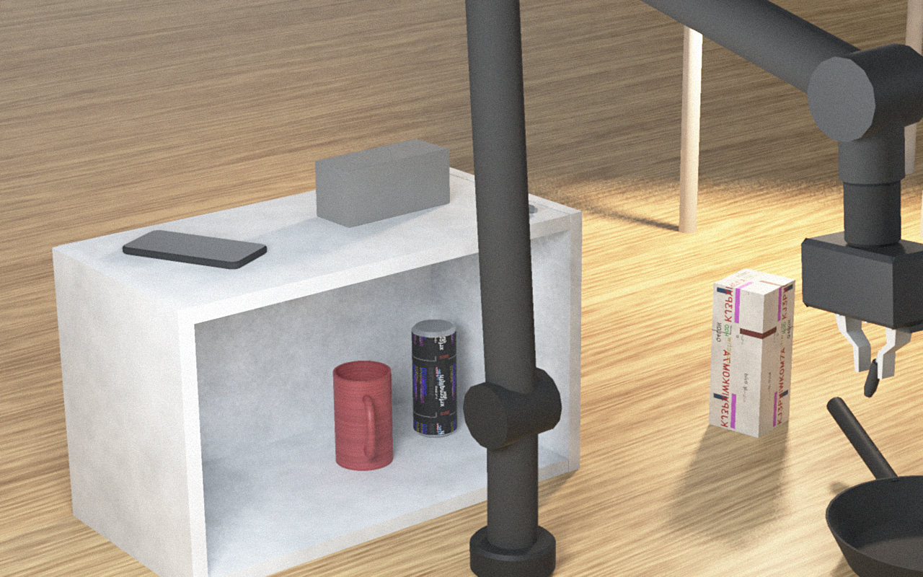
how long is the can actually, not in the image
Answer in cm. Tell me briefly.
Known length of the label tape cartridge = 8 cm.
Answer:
The longest visible dimension of the can is 14 centimeters.
